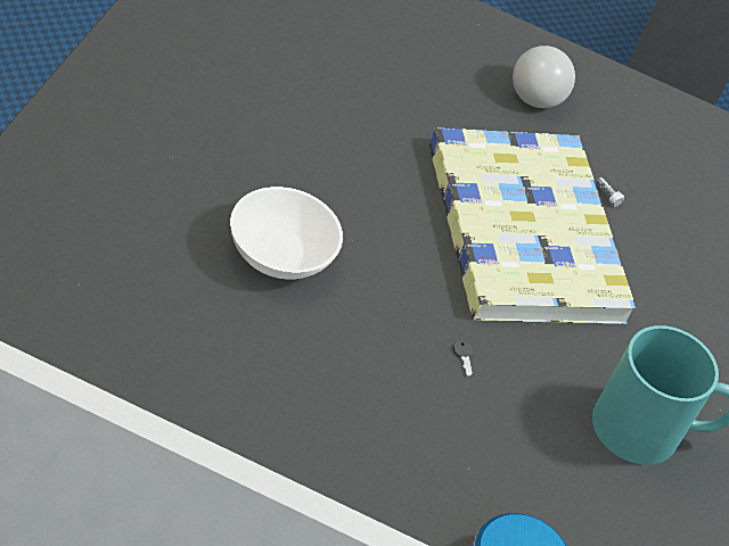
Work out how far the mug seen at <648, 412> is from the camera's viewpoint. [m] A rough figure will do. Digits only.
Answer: 1.5
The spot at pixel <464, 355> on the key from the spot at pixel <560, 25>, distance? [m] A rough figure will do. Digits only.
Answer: 1.6
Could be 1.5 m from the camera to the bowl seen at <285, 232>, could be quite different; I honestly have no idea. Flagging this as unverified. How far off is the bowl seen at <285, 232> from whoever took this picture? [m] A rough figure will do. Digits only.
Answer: 1.6
